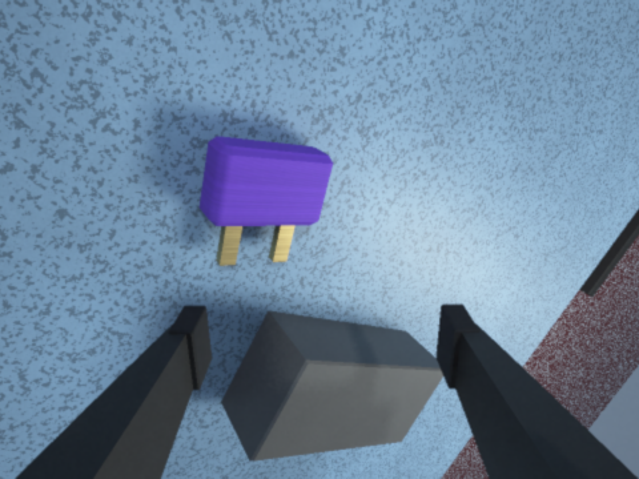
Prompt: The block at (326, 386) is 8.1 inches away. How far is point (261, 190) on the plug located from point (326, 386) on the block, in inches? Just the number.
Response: 3.9

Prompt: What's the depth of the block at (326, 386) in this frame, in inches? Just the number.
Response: 8.1

